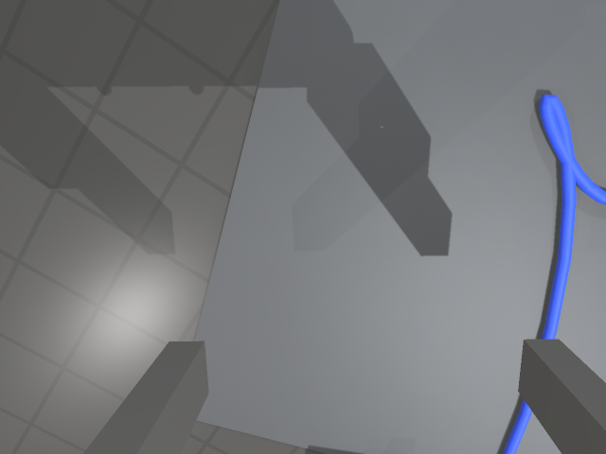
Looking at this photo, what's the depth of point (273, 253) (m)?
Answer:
Around 0.196 m.
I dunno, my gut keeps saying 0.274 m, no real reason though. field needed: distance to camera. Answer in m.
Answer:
About 0.196 m.
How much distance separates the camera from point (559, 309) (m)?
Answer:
0.188 m from the camera.
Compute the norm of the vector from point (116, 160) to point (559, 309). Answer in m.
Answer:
Somewhere around 0.212 m.
